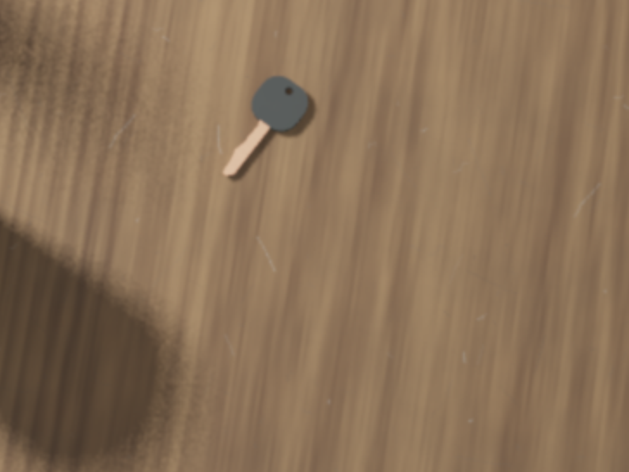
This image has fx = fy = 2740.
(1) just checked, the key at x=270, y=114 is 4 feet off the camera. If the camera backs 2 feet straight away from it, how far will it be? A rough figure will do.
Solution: 6 feet
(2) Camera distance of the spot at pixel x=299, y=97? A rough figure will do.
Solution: 4 feet
